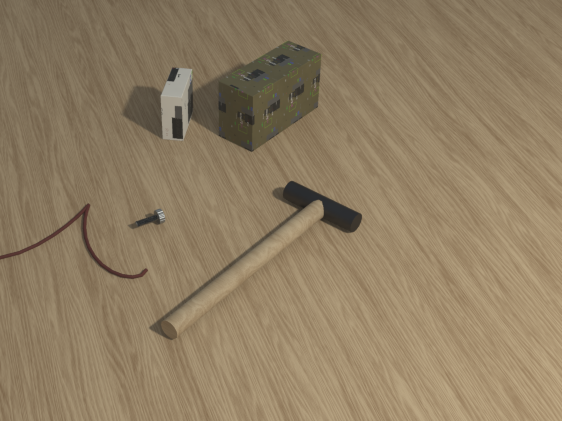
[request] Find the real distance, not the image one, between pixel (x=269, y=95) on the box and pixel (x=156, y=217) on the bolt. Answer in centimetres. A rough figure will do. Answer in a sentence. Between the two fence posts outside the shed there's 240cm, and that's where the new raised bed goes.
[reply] Pixel (x=269, y=95) on the box and pixel (x=156, y=217) on the bolt are 25cm apart.
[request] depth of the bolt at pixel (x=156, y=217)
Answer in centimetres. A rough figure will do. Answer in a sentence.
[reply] Along the camera's viewing axis, the bolt at pixel (x=156, y=217) is 123cm out.
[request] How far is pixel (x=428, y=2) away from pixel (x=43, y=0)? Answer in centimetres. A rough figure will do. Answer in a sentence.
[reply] A straight line from pixel (x=428, y=2) to pixel (x=43, y=0) would be 71cm long.
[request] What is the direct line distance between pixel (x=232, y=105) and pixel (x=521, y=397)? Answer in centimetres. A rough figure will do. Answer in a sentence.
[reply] As the crow flies, pixel (x=232, y=105) to pixel (x=521, y=397) is 58cm.
